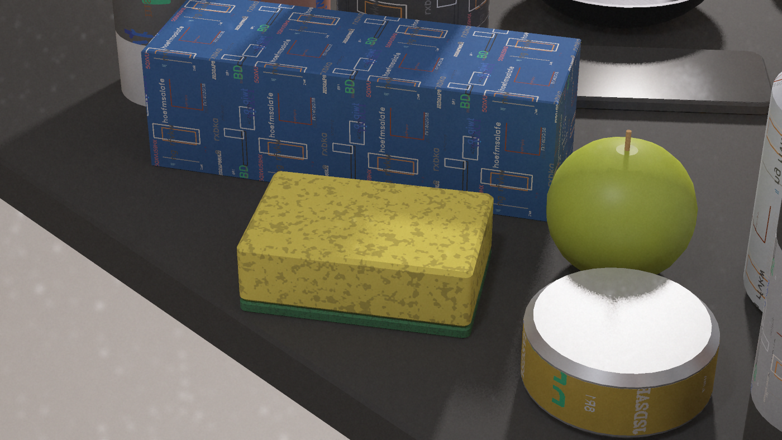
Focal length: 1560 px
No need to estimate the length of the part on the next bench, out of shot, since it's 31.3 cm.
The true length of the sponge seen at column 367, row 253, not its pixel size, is 11.8 cm.
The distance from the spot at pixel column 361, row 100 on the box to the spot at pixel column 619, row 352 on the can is 21.2 cm.
